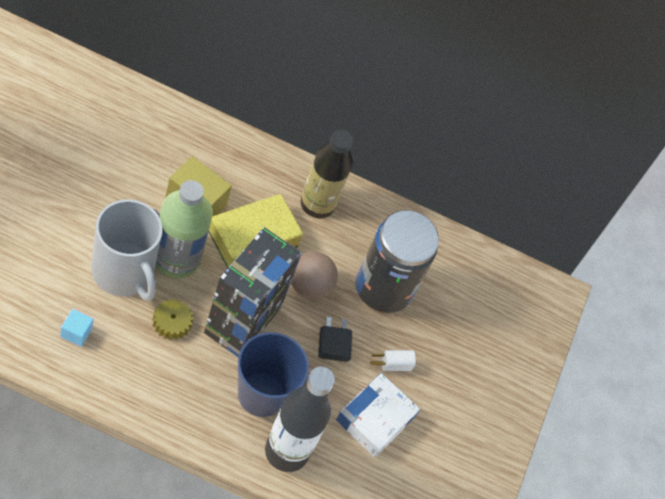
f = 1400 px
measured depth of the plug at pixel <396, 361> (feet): 6.2
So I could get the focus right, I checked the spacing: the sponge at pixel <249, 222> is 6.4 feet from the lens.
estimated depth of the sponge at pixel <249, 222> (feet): 6.4
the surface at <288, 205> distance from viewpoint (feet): 6.6
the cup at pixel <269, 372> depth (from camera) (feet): 6.2
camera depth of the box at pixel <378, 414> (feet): 6.1
